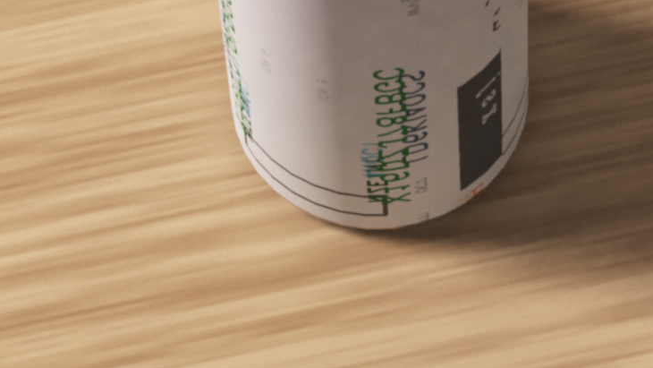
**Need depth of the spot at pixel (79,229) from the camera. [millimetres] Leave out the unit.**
1117

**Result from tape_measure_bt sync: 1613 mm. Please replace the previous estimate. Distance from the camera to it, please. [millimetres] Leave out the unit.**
1613

